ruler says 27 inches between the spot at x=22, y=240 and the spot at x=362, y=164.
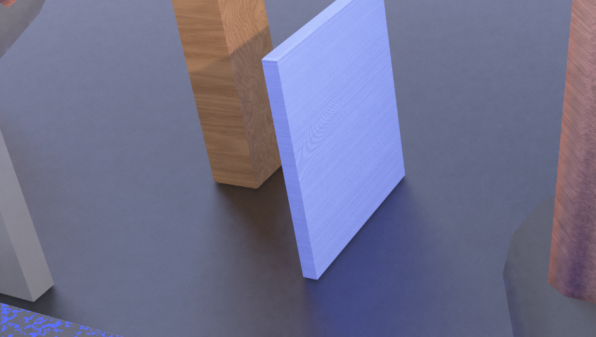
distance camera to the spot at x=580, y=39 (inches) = 11
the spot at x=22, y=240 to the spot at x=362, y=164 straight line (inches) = 27
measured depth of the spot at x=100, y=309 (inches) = 74
